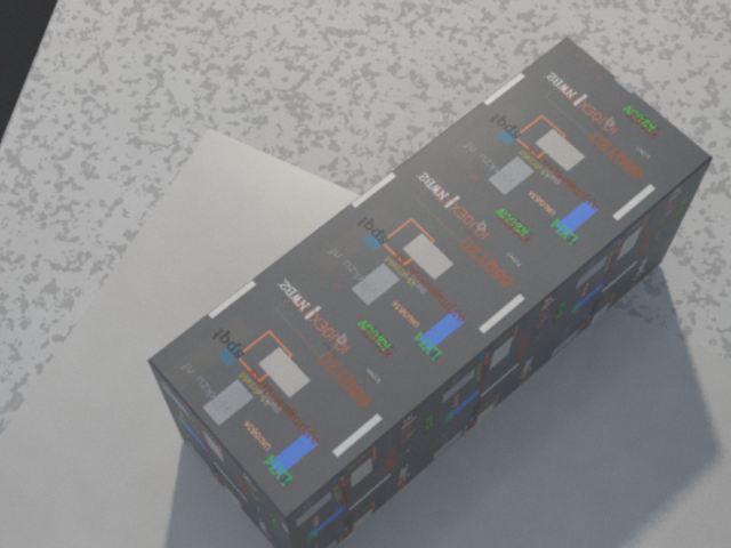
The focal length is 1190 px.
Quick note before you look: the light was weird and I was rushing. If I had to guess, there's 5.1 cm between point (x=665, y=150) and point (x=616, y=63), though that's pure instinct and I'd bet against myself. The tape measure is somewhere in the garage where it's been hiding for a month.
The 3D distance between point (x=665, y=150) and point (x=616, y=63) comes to 12.8 cm.
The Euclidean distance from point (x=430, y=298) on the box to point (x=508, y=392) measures 8.3 cm.
